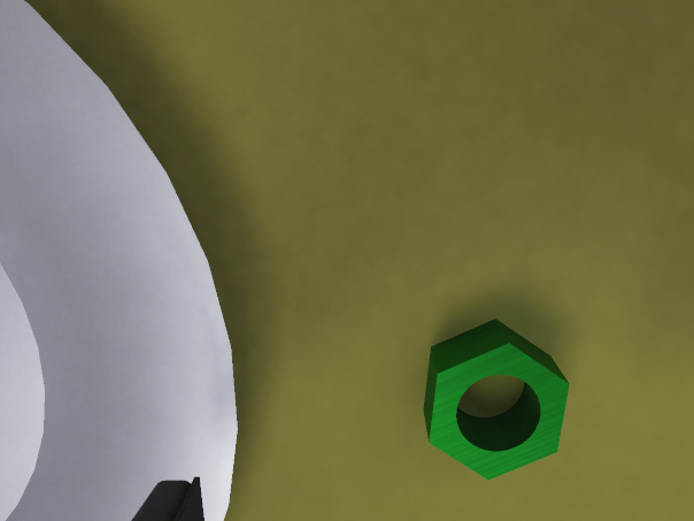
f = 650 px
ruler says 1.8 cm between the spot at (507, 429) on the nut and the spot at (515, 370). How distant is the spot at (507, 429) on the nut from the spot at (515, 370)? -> 1.8 cm.
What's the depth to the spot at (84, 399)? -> About 13.4 cm.
